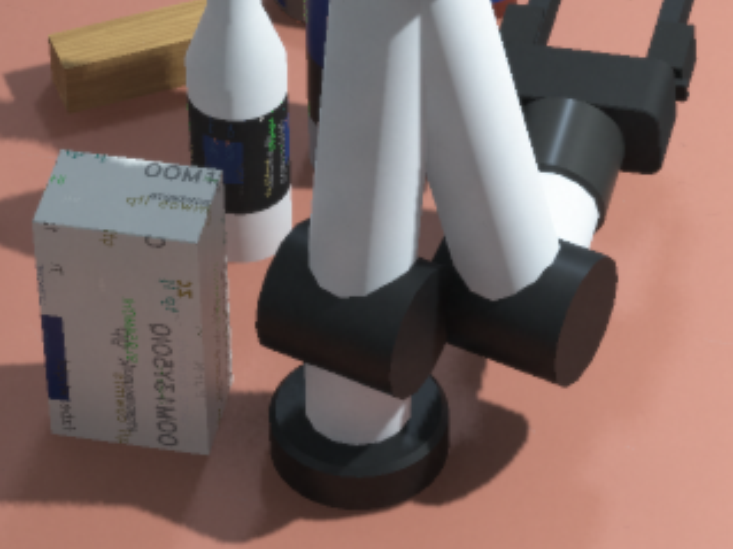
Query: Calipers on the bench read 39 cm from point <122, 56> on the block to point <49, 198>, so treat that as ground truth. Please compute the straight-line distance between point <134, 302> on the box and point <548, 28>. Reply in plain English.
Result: The 3D distance between point <134, 302> on the box and point <548, 28> comes to 42 cm.
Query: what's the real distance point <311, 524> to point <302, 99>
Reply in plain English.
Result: Between point <311, 524> and point <302, 99>, the distance is 47 cm.
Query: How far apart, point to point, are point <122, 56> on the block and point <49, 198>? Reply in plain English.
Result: As the crow flies, point <122, 56> on the block to point <49, 198> is 39 cm.
